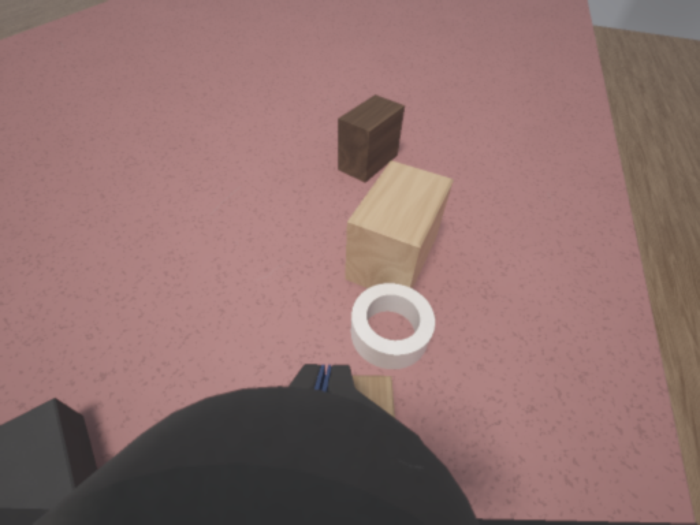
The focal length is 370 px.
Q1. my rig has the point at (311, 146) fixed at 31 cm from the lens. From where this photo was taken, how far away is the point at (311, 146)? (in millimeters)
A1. 310 millimeters

